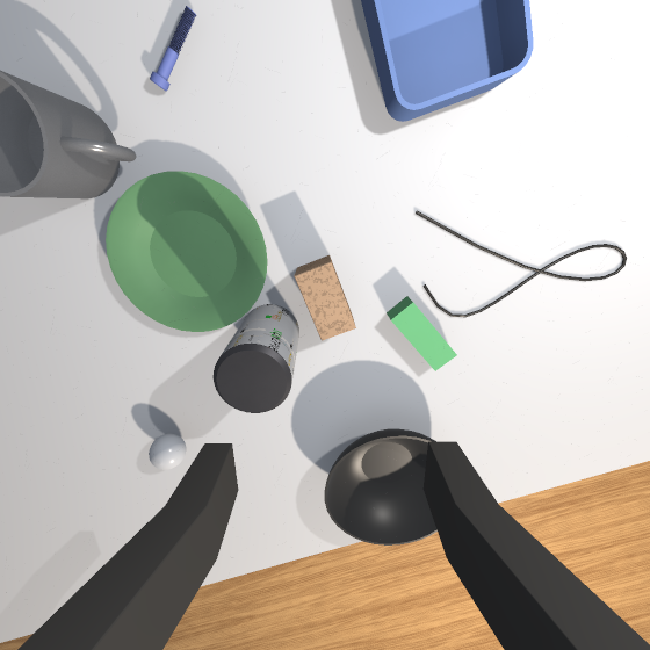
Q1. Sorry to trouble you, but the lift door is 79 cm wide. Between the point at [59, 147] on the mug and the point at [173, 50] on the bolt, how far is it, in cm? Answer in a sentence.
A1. The vector from the point at [173, 50] on the bolt to the point at [59, 147] on the mug has a length of 13.1 centimetres.

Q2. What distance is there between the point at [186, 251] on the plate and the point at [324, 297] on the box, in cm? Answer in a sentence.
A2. Going straight from the point at [186, 251] on the plate to the point at [324, 297] on the box covers 15.8 centimetres.

